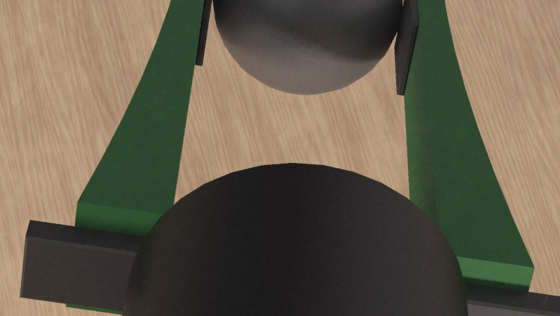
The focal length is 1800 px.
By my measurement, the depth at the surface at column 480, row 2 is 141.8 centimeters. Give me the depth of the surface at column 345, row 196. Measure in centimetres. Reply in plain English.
In camera coordinates, the surface at column 345, row 196 has a depth of 24 centimeters.
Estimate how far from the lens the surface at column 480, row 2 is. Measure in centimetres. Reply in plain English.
In camera coordinates, the surface at column 480, row 2 has a depth of 141.8 centimeters.
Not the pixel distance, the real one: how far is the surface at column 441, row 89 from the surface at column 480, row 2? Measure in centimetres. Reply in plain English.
Between the surface at column 441, row 89 and the surface at column 480, row 2, the distance is 112.6 centimeters.
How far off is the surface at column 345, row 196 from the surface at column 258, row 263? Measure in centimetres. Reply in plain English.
Going straight from the surface at column 258, row 263 to the surface at column 345, row 196 covers 2 centimeters.
